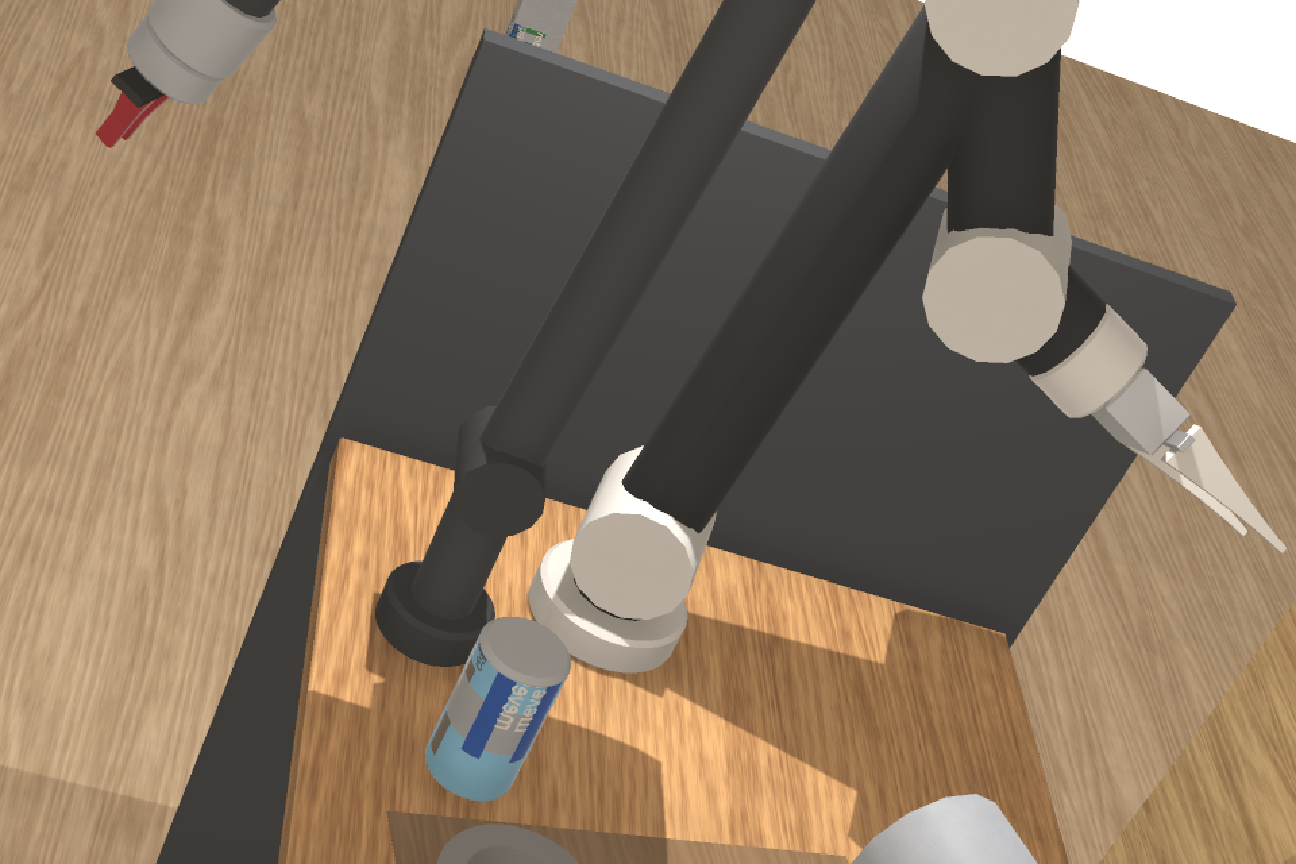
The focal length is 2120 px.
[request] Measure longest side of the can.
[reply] 0.4 feet.
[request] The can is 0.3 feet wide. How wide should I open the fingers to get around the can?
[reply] 0.3 feet.
